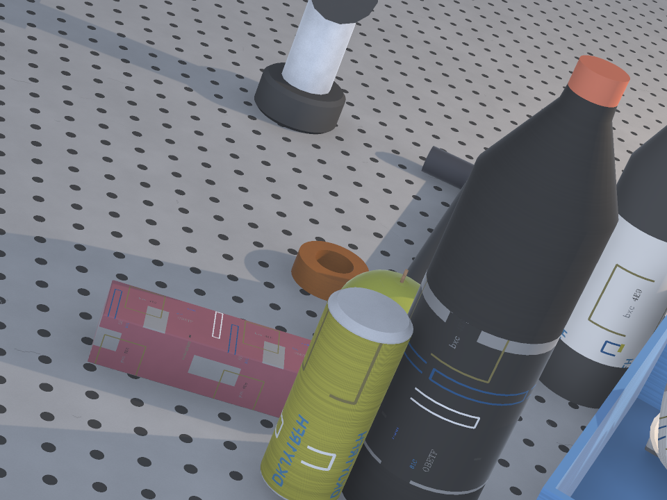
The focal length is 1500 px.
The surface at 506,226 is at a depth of 823 mm.
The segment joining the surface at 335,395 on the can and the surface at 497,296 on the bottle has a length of 112 mm.
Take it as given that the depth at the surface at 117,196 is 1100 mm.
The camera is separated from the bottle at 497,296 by 793 mm.
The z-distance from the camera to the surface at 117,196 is 1100 mm.
